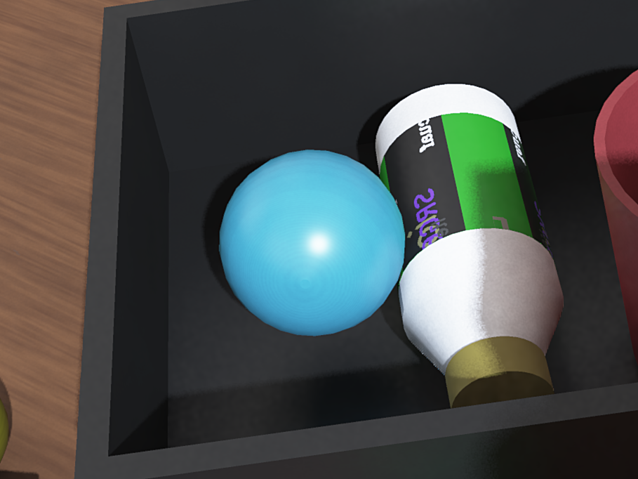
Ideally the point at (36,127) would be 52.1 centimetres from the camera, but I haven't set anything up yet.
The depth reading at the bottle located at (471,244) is 40.6 centimetres.
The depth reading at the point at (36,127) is 55.4 centimetres.
